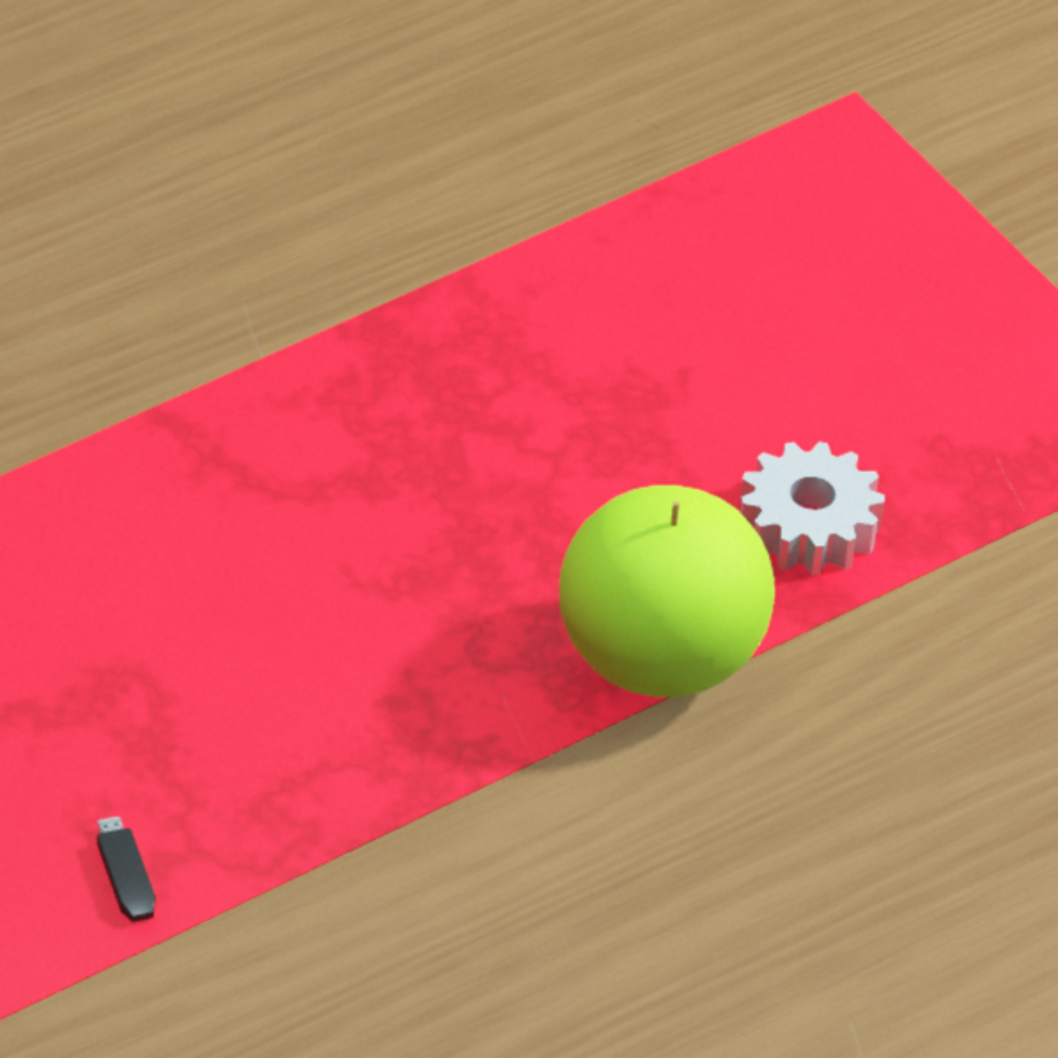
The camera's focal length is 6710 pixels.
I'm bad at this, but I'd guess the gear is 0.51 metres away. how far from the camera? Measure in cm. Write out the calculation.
Physical size ≈ 4.9 cm
Opposite edges: (741, 509), (881, 509)
Size in the image = 881 - 741 = 140 px
Distance = focal length * physical size / size in the image = 6710 * 4.9 / 140 = 234.8 cm
